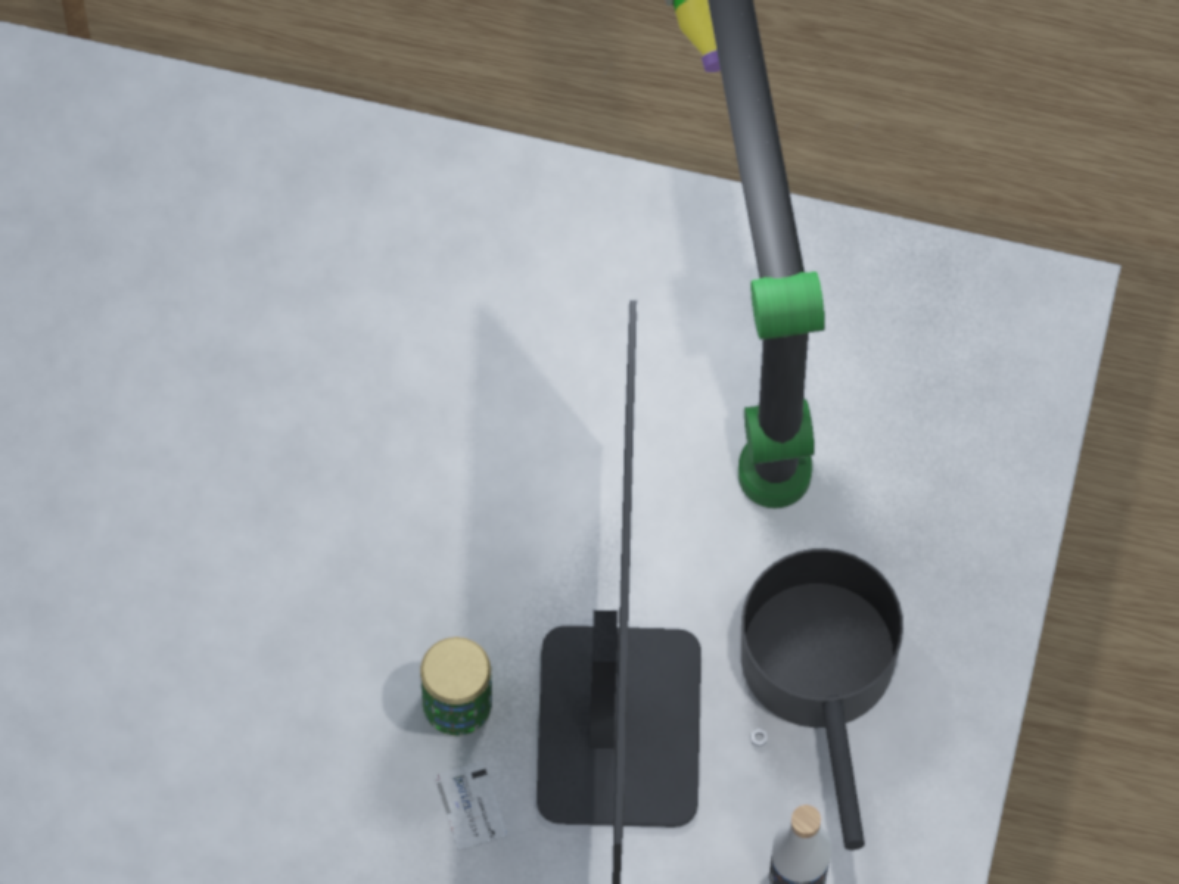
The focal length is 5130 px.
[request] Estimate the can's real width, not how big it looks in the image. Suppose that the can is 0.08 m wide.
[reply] 0.08 m
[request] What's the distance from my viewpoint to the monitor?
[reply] 5.87 m
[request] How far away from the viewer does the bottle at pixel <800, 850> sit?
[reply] 5.77 m
